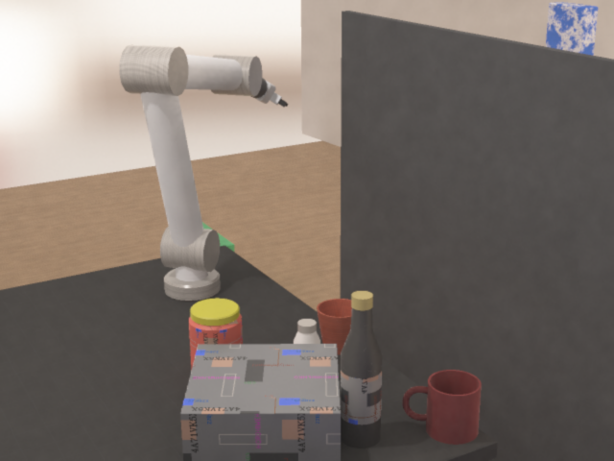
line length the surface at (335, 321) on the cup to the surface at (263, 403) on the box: 33 cm
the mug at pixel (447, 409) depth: 134 cm
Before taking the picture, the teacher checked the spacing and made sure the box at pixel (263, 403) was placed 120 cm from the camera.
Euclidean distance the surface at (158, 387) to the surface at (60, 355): 21 cm
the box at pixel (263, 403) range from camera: 120 cm
